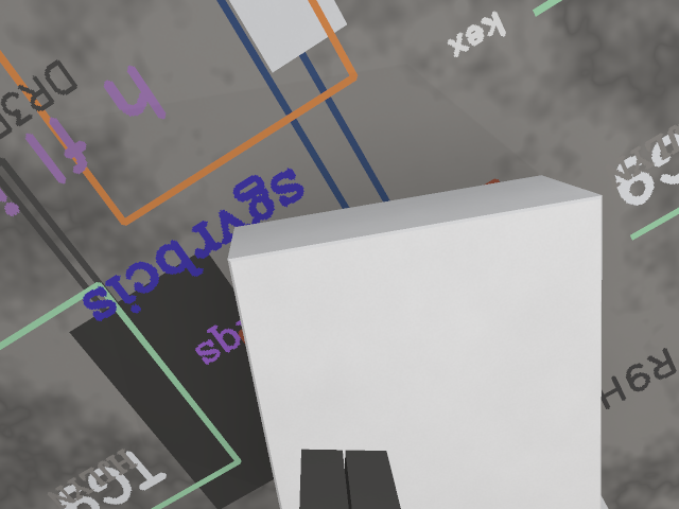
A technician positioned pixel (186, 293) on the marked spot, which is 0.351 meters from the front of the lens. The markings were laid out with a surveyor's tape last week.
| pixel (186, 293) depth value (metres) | 0.351 |
